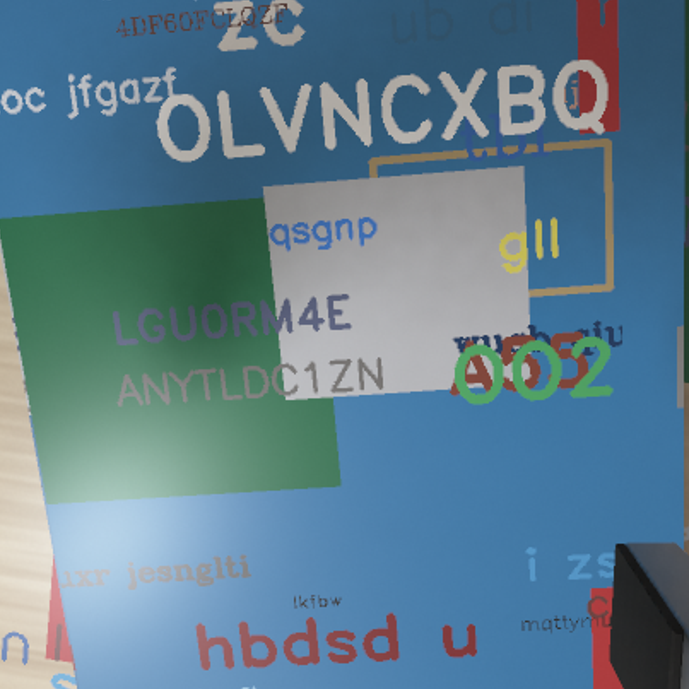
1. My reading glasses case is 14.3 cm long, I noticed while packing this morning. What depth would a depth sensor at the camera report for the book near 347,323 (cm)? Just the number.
14
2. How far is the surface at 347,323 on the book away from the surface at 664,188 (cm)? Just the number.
6.2
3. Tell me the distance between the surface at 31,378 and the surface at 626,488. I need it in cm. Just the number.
11.7
